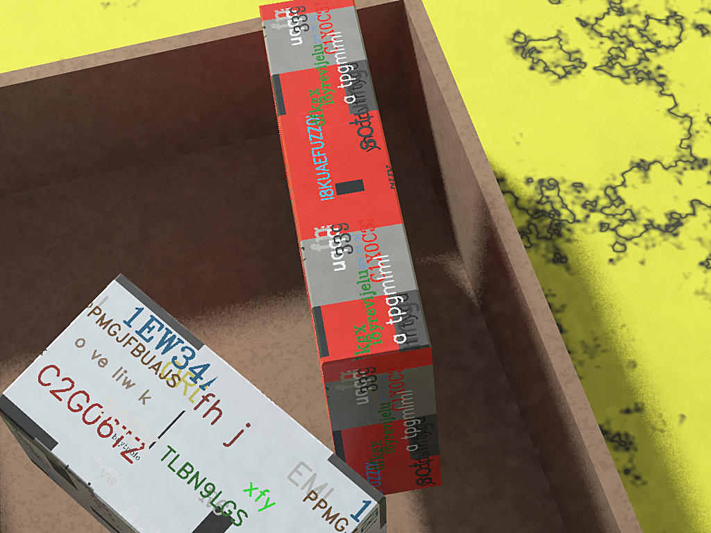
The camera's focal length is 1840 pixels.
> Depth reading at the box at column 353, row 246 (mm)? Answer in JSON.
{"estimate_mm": 644}
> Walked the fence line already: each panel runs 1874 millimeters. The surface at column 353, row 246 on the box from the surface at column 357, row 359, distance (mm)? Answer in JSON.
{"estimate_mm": 48}
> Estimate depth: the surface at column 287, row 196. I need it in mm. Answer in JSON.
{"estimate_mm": 823}
